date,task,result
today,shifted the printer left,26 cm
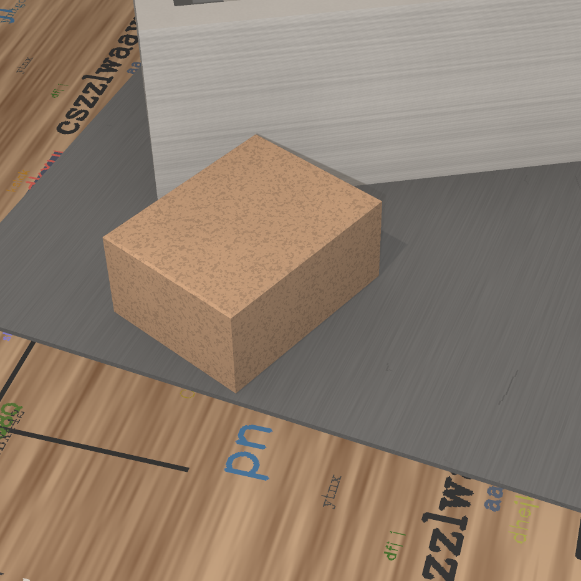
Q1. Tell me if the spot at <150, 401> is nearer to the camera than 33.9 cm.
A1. no

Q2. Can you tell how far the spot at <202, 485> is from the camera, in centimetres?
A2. 37.5 cm

